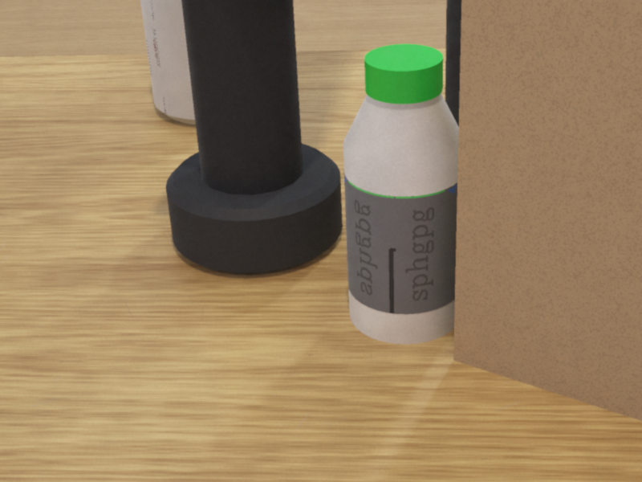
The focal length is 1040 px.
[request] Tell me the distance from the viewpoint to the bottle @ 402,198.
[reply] 398 millimetres.
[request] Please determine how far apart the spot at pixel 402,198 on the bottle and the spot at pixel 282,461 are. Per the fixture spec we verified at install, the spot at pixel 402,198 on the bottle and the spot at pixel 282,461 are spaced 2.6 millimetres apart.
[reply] Roughly 108 millimetres. The 2.6 millimetres figure must have the wrong number or unit.
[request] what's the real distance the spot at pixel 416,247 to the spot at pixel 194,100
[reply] 133 millimetres.
